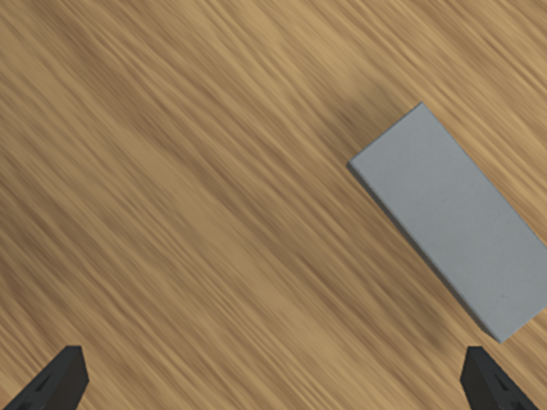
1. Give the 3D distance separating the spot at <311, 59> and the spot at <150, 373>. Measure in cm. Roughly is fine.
11
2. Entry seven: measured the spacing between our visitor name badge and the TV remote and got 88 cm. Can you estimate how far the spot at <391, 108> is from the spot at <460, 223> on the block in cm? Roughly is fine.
4
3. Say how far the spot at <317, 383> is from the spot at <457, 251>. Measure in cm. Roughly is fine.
6
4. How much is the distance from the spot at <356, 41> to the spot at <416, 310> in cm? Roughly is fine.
9
